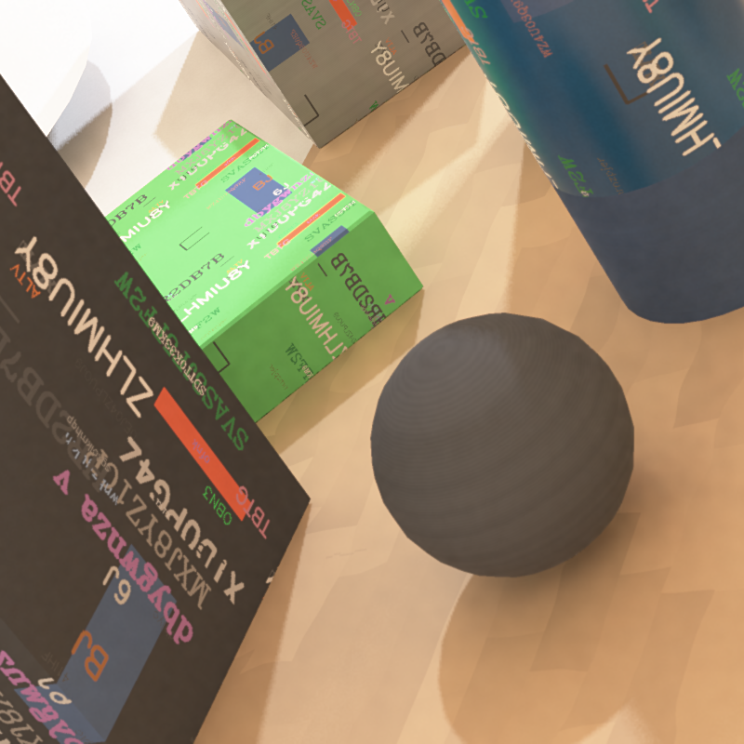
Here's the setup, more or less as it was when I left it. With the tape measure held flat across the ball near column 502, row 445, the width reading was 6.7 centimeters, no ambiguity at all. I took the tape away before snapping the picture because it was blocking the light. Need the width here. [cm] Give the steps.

Physical span = 6.7 cm (as stated)
Answer: 6.7 cm
